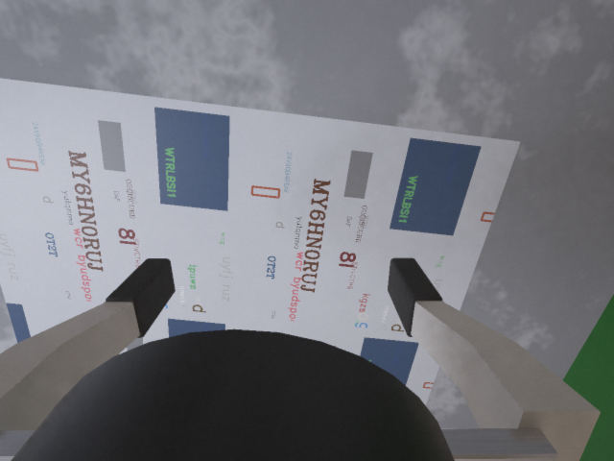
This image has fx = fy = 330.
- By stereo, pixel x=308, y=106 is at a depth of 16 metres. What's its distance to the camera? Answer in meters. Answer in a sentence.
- I think there's been a mix-up: it looks like 0.168 metres, not 16 metres.
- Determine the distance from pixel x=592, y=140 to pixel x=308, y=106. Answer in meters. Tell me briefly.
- About 0.151 metres.
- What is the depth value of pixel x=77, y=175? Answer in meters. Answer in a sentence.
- I'd estimate 0.182 metres.
